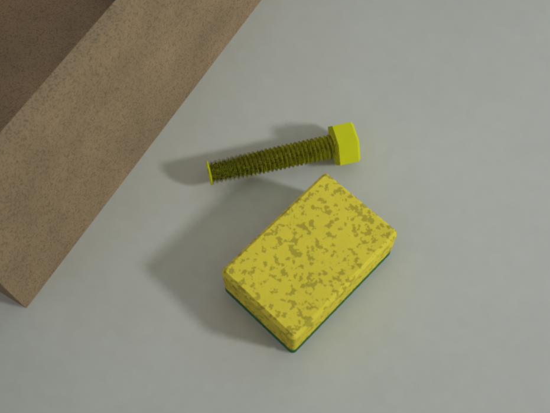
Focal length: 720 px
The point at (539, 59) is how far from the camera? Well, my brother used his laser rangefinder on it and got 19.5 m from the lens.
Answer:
That 19.5 m doesn't fit this picture. I'd estimate 19.5 inches.
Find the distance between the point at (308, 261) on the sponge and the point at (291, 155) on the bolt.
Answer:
3 inches
